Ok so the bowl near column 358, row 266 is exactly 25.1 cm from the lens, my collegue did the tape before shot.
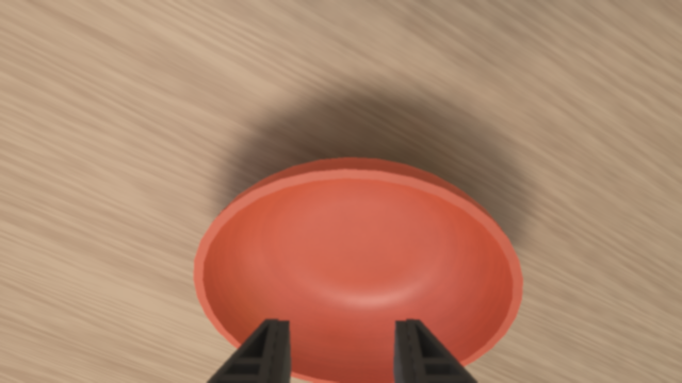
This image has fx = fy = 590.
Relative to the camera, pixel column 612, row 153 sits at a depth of 21.2 cm.
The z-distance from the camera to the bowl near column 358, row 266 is 25.1 cm.
